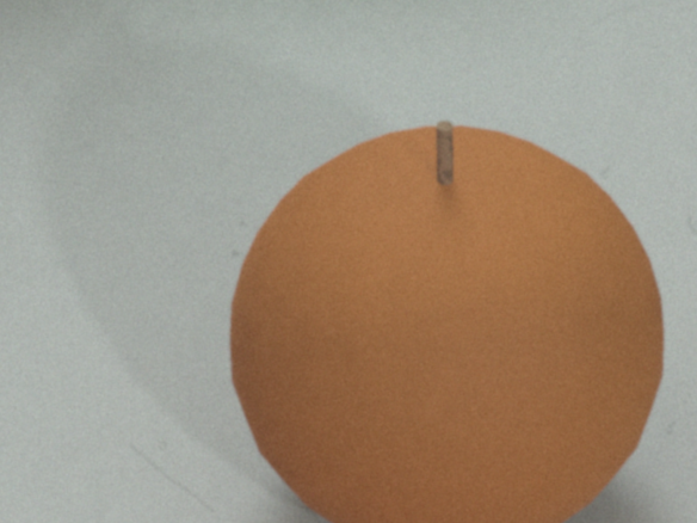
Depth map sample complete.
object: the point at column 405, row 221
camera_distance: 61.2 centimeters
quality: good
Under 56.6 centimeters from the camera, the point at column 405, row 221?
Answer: no
